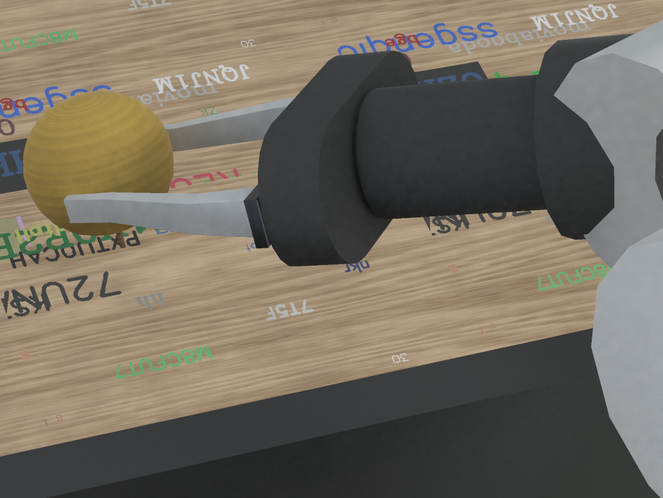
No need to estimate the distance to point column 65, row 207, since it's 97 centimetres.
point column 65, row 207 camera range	97 centimetres
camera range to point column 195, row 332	197.3 centimetres
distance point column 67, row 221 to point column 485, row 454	21.8 centimetres
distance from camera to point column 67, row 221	97.6 centimetres
